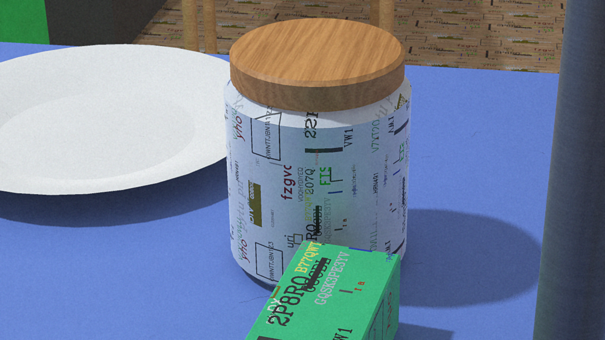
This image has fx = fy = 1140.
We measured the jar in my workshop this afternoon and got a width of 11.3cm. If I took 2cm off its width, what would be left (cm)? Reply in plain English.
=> That would be 9.3cm.
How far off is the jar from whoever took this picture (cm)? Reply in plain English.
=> The camera is separated from the jar by 66cm.
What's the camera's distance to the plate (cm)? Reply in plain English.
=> The z-distance from the camera to the plate is 94.2cm.
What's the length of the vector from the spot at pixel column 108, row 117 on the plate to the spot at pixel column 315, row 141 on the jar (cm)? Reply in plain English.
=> The spot at pixel column 108, row 117 on the plate and the spot at pixel column 315, row 141 on the jar are 32.9cm apart.
